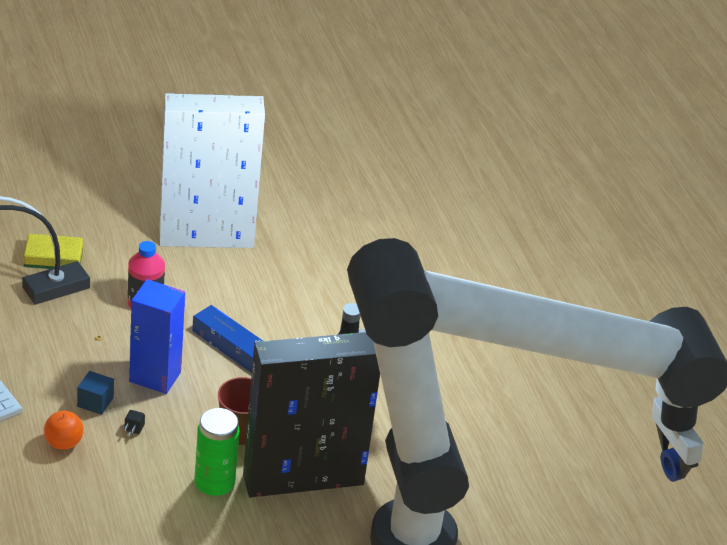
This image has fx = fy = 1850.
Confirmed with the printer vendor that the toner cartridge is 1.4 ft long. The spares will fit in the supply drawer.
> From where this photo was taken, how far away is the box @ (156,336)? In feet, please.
10.2 ft
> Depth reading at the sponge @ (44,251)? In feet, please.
11.2 ft
